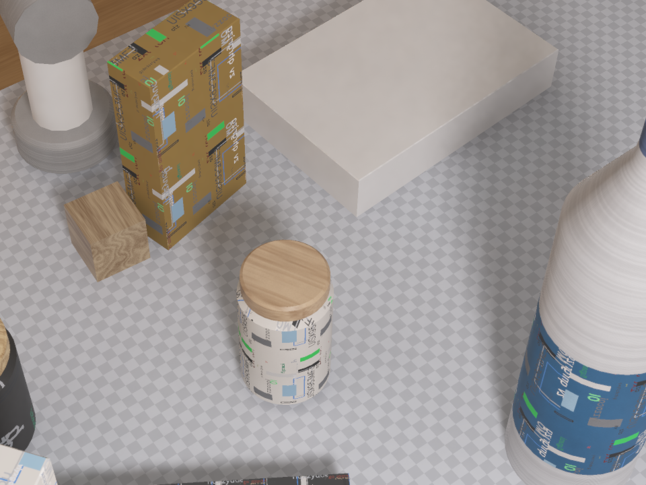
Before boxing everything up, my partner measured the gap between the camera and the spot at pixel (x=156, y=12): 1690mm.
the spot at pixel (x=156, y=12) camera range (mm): 1690
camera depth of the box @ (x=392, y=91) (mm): 1213
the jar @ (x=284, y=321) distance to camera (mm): 956
